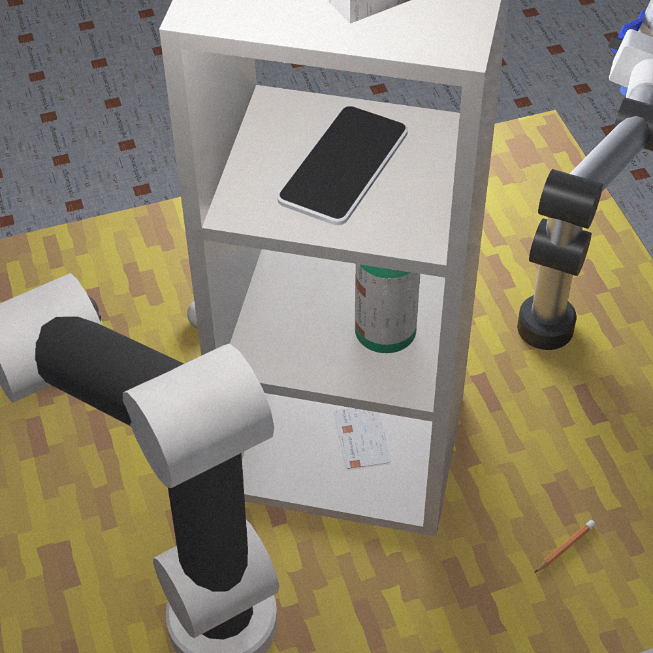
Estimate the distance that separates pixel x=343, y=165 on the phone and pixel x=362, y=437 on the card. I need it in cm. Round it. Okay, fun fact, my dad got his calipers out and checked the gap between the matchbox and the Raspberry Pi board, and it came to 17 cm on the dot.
45 cm
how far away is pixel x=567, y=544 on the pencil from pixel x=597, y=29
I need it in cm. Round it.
206 cm
